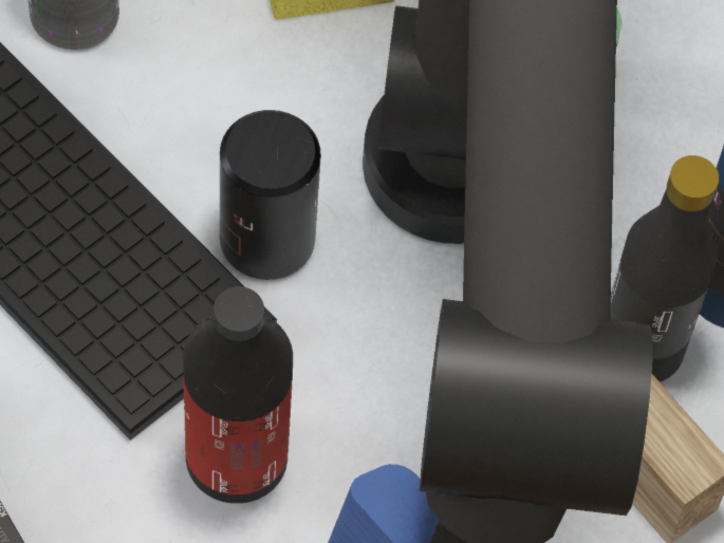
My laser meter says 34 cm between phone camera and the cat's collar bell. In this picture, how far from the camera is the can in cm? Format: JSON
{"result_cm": 177}

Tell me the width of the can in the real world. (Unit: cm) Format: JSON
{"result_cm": 6}

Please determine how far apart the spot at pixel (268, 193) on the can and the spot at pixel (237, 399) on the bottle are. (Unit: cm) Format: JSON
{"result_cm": 17}

